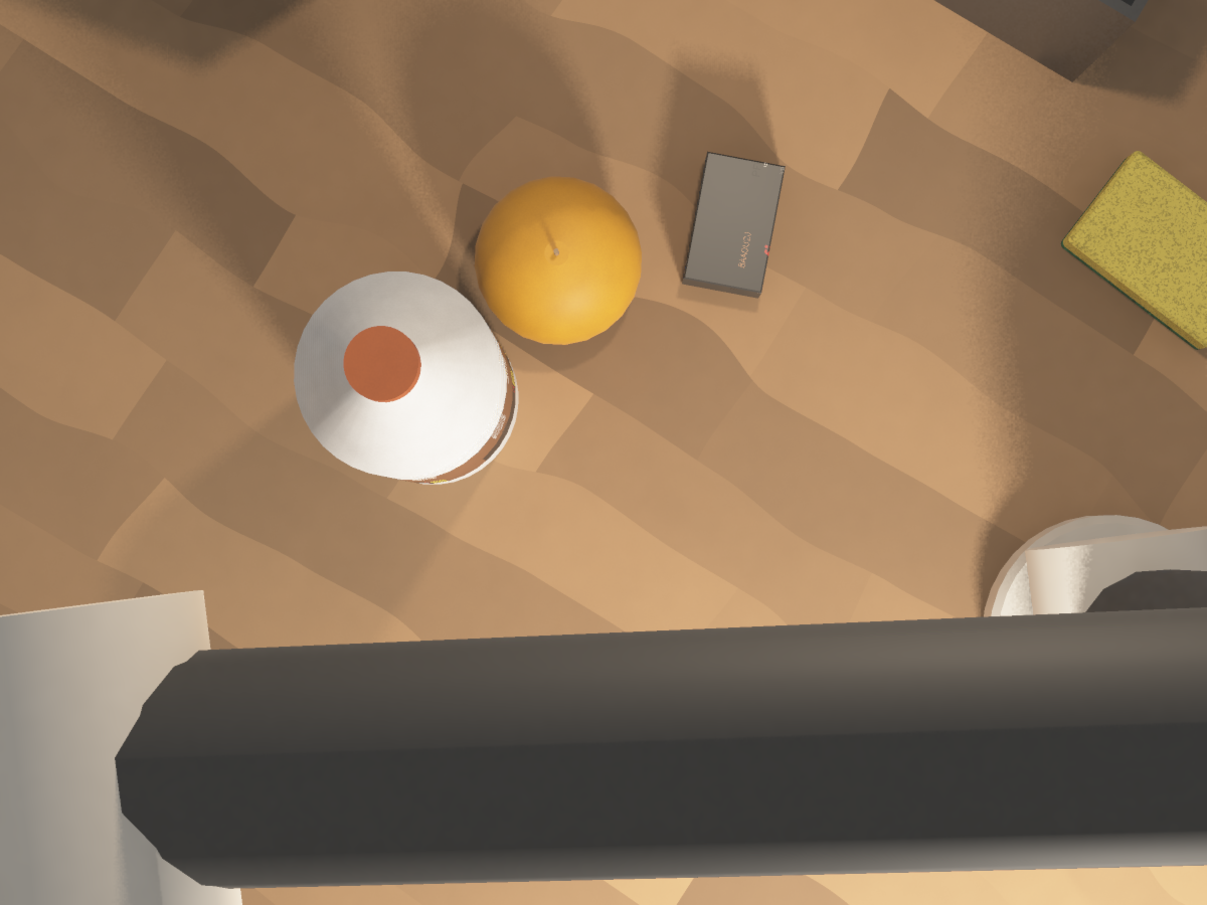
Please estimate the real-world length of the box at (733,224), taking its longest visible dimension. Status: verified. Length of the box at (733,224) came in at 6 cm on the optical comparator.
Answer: 6 cm
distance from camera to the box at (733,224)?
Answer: 122 cm
